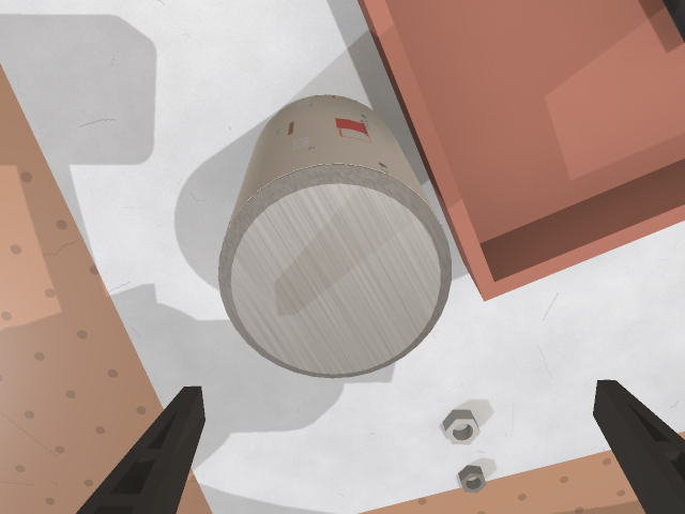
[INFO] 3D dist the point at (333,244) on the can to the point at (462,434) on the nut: 21 cm
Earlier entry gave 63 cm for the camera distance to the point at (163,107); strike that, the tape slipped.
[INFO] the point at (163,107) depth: 28 cm
